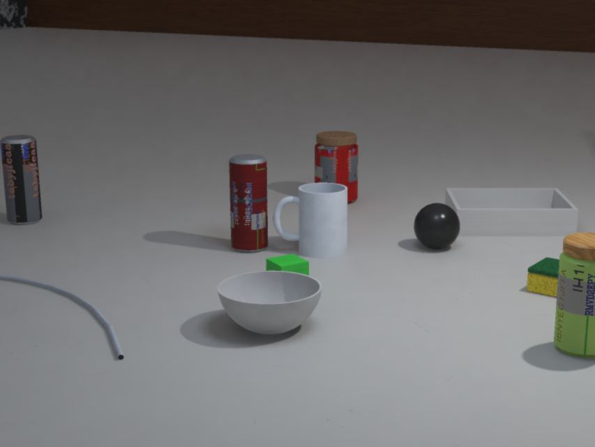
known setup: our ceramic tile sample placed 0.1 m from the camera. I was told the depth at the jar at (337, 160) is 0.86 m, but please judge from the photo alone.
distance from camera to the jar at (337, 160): 1.7 m.
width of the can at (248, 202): 0.05 m.
